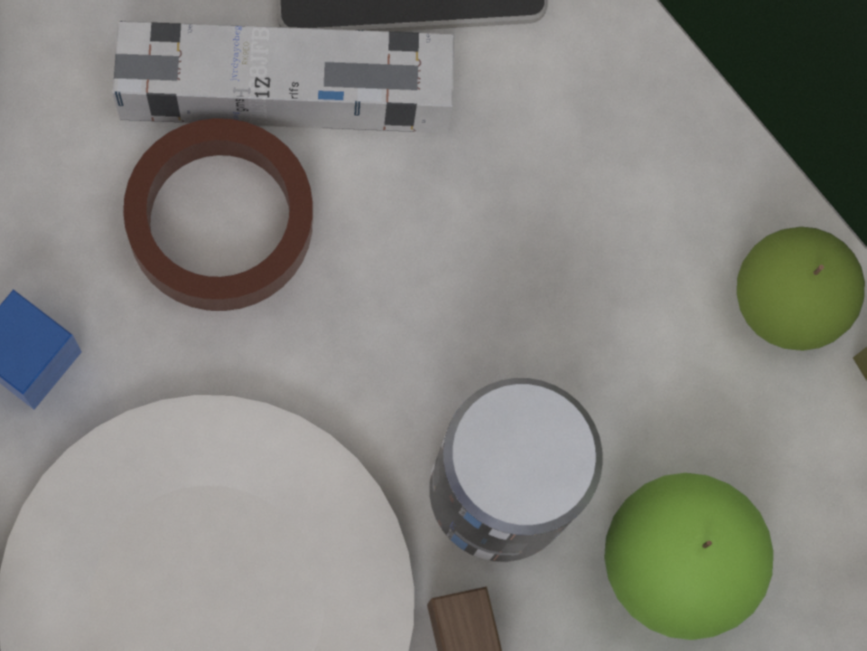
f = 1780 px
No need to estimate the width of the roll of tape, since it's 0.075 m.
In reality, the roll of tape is 0.075 m wide.
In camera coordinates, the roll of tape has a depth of 0.718 m.
